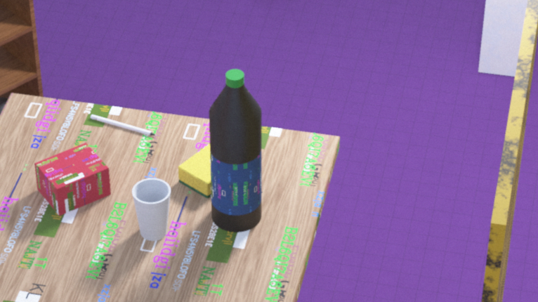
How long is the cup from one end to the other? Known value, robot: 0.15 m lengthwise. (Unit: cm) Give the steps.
True span ≈ 15.0 cm (your figure)
No estimate is needed, so the answer is 15.0 cm.
